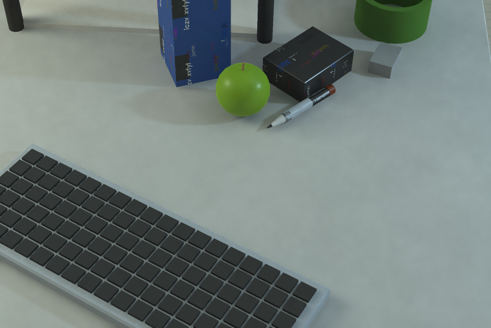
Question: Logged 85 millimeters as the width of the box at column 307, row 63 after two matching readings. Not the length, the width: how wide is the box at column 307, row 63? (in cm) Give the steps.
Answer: Real size ≈ 8.5 cm (as stated)
So the width is 8.5 cm.
